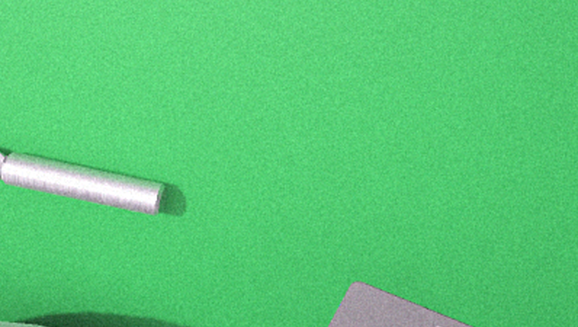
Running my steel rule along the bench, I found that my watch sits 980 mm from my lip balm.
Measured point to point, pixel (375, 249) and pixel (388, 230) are 8 mm apart.
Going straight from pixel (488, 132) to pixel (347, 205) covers 49 mm.
